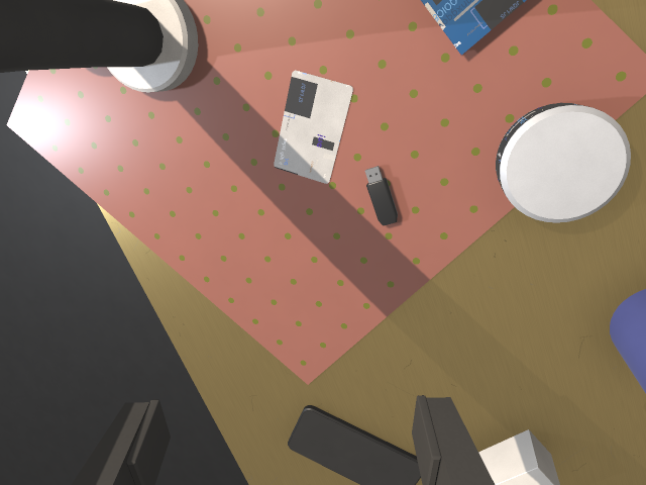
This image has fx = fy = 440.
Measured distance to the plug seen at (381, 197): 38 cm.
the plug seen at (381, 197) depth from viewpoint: 38 cm
